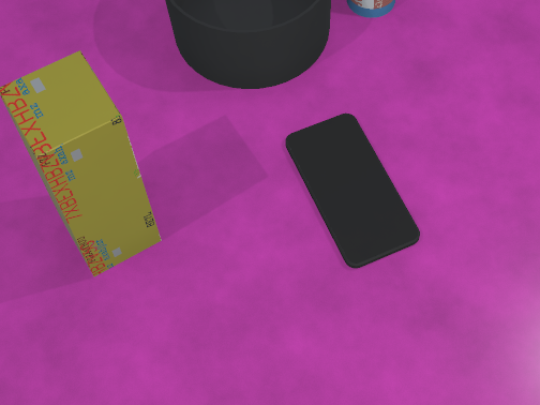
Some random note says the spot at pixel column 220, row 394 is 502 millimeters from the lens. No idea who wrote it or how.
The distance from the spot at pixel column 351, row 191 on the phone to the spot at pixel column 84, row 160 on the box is 277 millimeters.
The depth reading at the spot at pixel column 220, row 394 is 838 millimeters.
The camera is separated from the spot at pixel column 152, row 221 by 873 millimeters.
